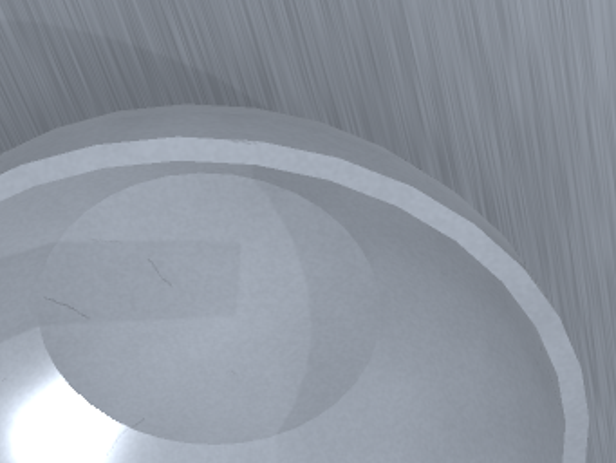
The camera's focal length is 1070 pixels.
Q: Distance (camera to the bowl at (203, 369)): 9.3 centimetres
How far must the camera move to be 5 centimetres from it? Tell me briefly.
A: Going by the figure you gave, it's 4.3 centimetres.
